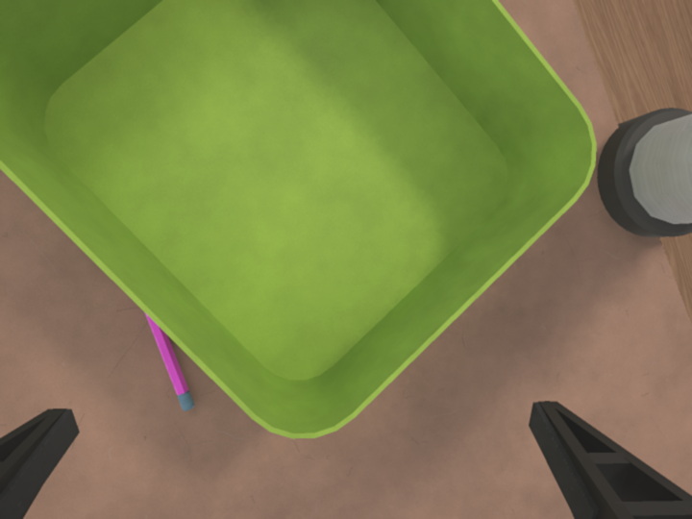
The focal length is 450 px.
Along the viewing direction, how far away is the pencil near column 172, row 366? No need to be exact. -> 28 centimeters or so.
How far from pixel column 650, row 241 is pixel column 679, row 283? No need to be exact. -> The distance is about 115 centimeters.
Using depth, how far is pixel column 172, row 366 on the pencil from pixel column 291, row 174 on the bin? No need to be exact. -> That's roughly 14 centimeters.
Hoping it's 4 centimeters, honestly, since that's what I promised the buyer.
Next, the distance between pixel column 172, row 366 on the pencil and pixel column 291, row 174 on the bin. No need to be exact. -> I get 14 centimeters.
